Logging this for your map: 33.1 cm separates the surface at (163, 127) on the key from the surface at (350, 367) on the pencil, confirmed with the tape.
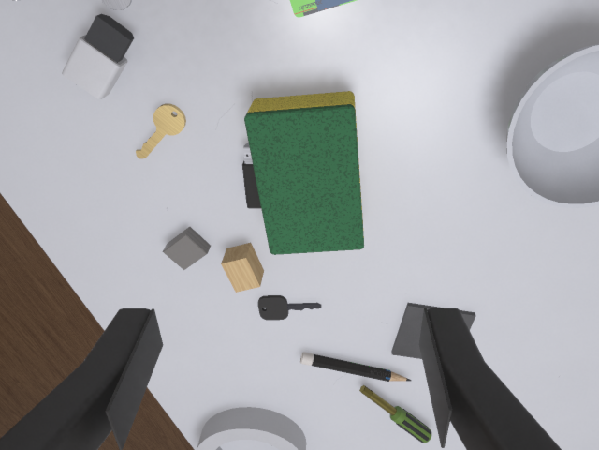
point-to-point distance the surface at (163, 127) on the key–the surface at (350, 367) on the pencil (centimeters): 33.1
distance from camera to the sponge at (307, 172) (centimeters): 39.6
